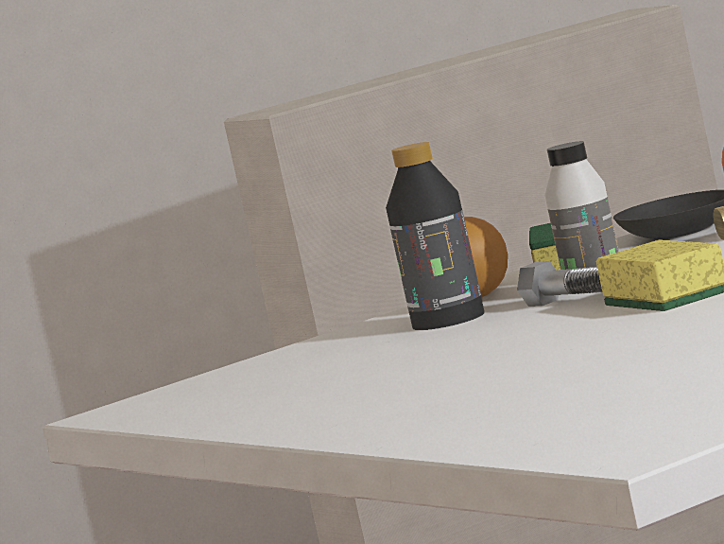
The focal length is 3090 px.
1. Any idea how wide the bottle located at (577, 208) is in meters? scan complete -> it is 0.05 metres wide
0.05 metres.
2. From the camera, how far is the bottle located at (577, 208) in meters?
2.55 metres.
